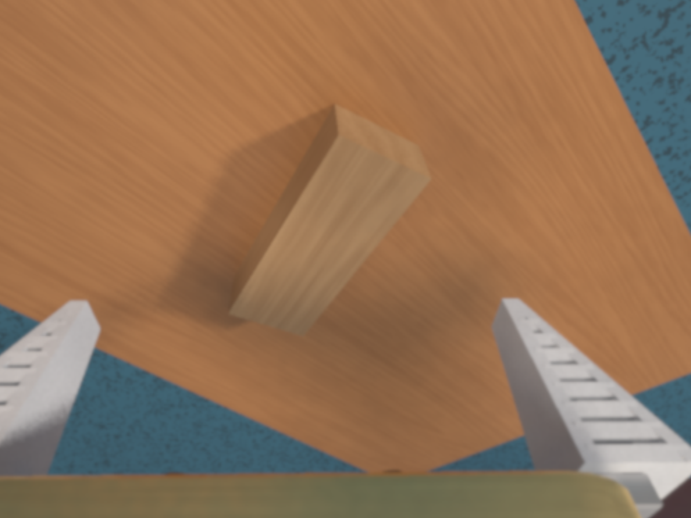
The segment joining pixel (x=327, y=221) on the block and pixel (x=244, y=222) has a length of 4 cm.
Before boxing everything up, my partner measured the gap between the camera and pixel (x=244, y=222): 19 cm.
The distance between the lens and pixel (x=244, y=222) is 19 cm.
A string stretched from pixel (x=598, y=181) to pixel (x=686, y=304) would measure 11 cm.
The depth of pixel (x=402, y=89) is 16 cm.
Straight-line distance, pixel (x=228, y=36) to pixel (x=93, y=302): 15 cm.
